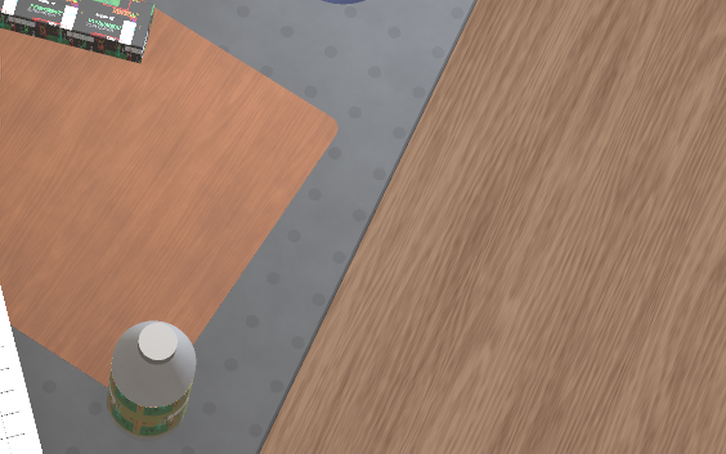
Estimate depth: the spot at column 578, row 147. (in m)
The spot at column 578, row 147 sits about 3.32 meters away.

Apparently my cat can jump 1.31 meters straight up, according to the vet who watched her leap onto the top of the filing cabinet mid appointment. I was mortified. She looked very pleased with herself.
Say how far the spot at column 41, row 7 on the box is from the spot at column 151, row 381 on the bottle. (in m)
Straight line: 0.39 meters.

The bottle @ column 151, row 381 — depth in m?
Roughly 2.17 meters.

